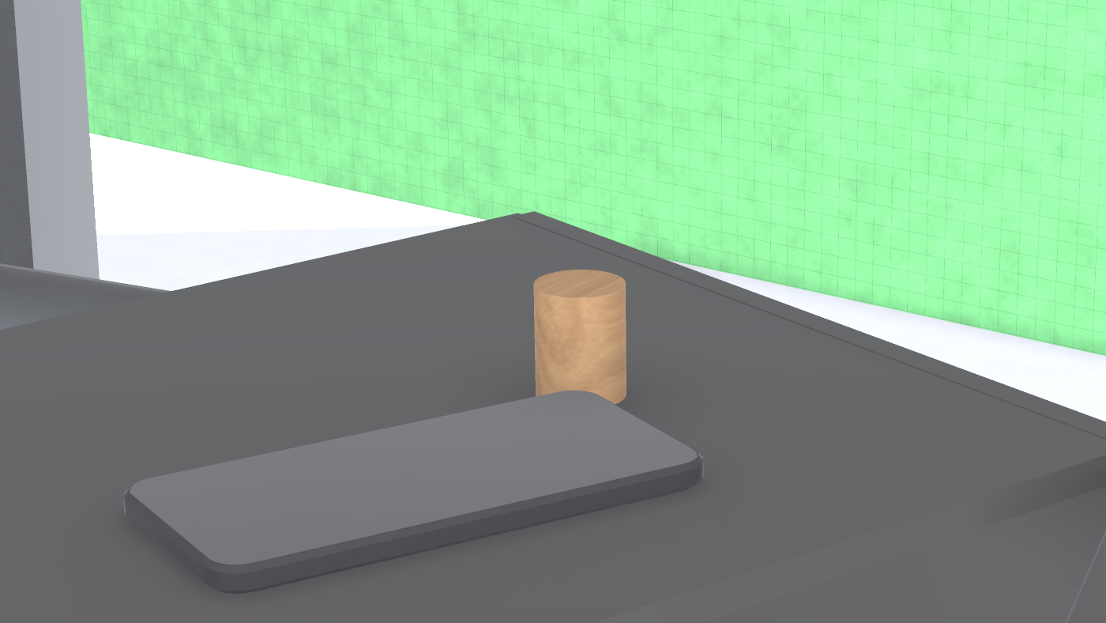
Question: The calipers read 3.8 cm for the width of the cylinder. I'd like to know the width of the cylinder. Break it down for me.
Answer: Actual size = 3.8 cm (given)
So the width is 3.8 cm.
